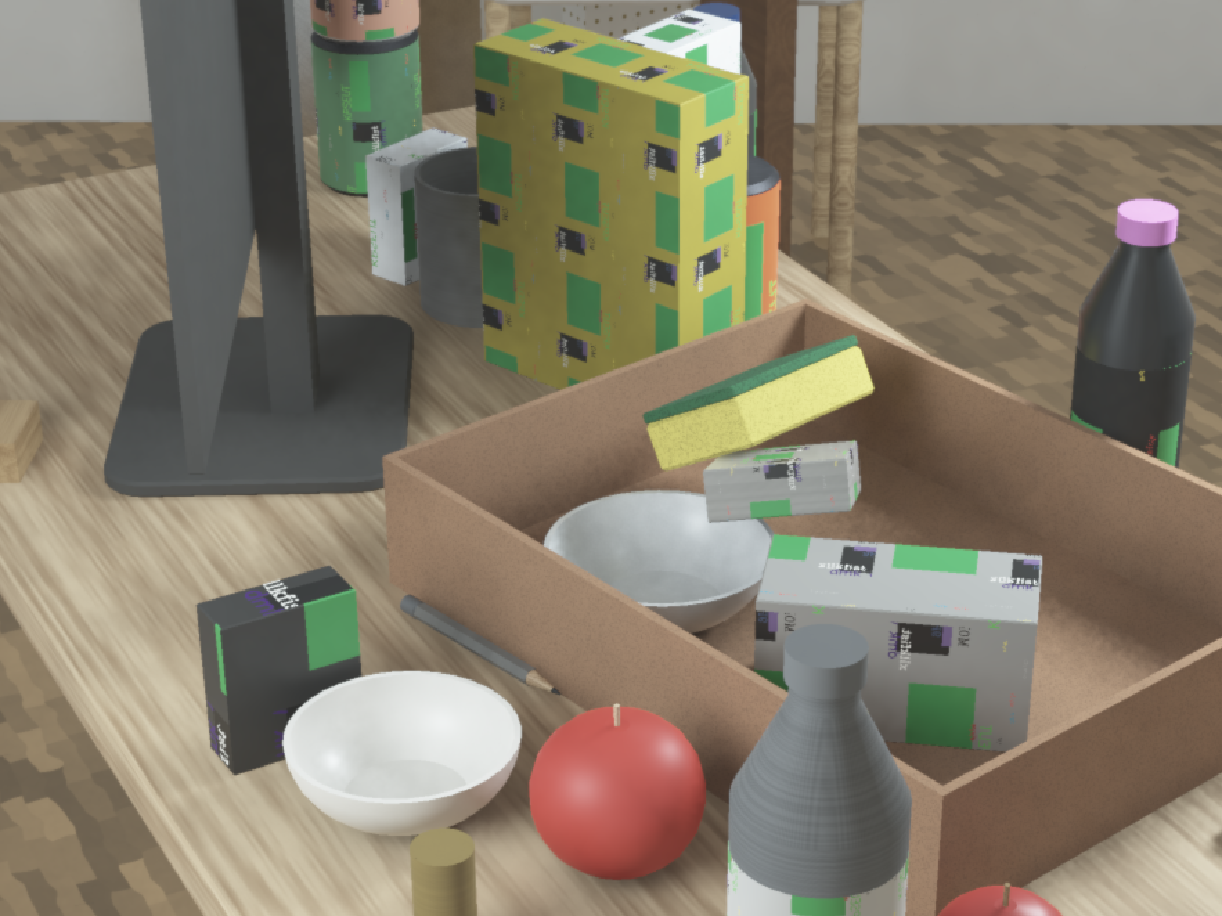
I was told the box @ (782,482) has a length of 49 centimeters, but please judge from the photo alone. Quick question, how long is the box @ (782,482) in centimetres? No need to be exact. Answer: 8 centimeters.
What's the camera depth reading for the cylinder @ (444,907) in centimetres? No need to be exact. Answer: 110 centimeters.
